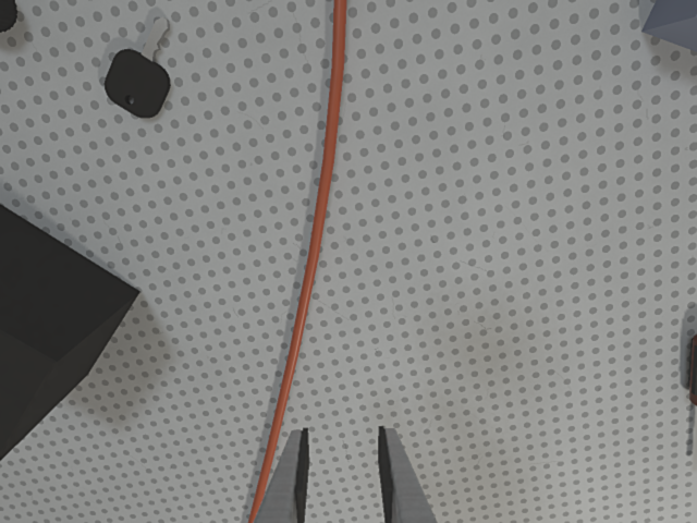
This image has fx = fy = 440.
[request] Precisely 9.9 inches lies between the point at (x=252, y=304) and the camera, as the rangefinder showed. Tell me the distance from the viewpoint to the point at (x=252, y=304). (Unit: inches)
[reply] 9.9
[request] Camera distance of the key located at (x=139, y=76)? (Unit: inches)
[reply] 8.2
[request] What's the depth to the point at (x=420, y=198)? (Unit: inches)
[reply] 9
